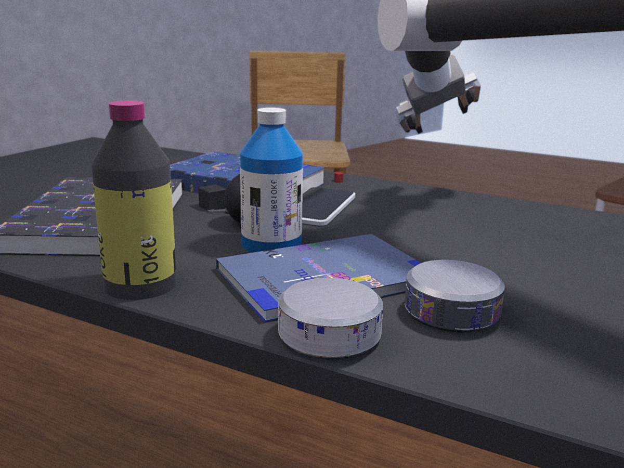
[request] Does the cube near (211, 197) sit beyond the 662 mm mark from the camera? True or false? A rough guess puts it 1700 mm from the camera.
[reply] true
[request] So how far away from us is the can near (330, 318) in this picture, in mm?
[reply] 468
